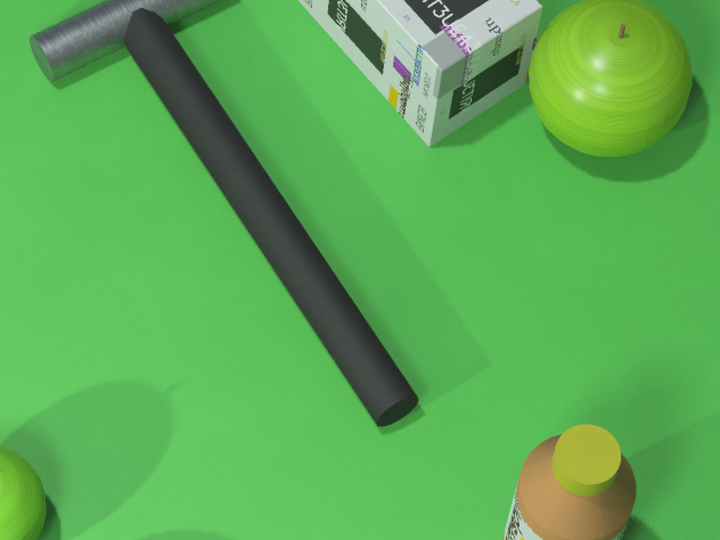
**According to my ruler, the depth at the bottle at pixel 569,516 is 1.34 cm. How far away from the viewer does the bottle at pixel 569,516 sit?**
1.34 cm can't be right. It looks like about 1.34 metres.

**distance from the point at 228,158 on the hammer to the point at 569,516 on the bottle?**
I'd say 0.28 metres.

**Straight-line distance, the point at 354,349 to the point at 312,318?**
0.03 metres

